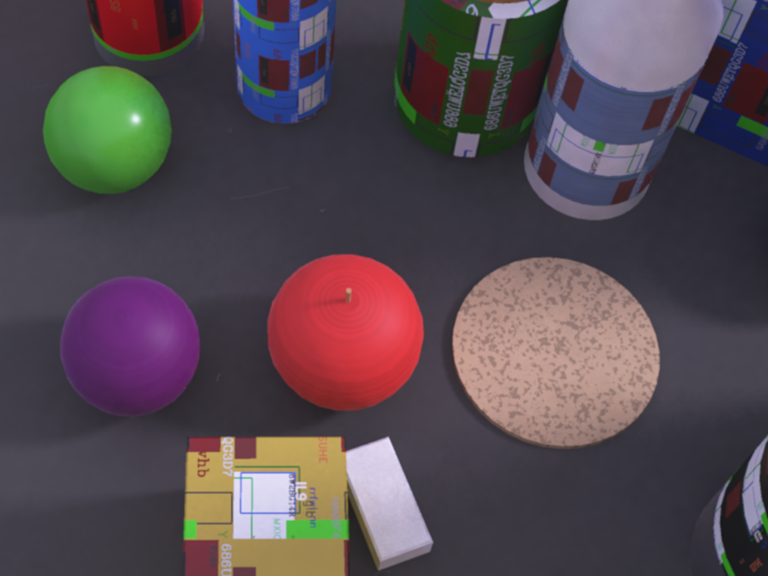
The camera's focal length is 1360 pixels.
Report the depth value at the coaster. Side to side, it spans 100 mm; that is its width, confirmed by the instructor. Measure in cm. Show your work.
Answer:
True size = 10.0 cm (given)
Endpoints: (468, 295), (642, 411)
Size in the image = sqrt((642 - 468)^2 + (411 - 295)^2) = 209 px
Distance from the camera = focal length * true size / size in the image = 1360 * 10.0 / 209 = 65.1 cm
